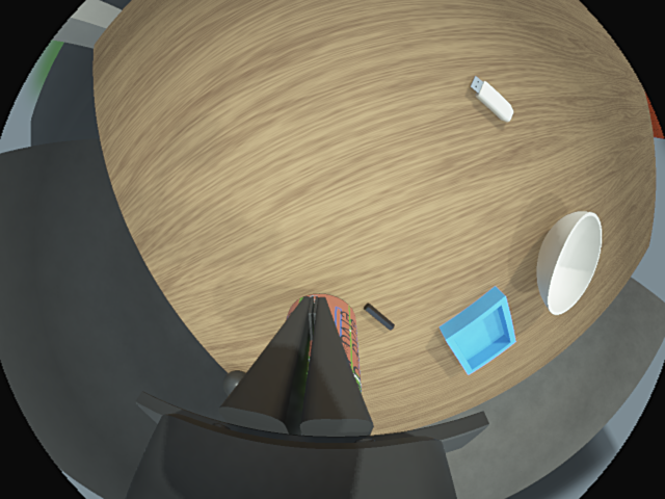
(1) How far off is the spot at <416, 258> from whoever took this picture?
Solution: 17.7cm or so.
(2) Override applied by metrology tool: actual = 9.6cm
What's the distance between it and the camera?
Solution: From what you told me, 9.6cm.
